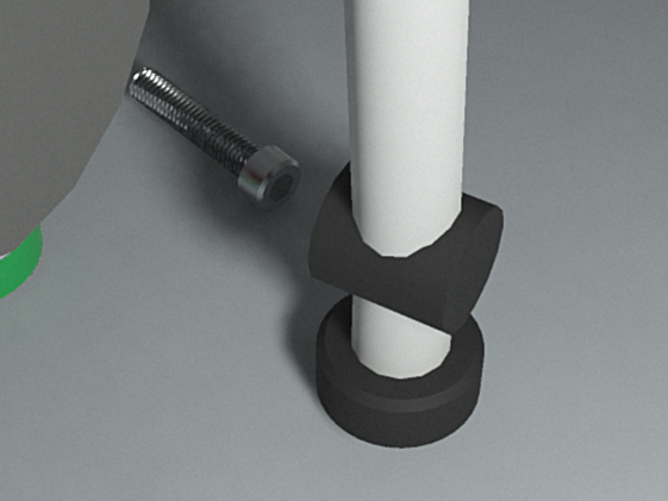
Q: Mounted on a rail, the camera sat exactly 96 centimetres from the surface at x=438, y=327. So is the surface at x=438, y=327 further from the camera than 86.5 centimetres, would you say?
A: yep
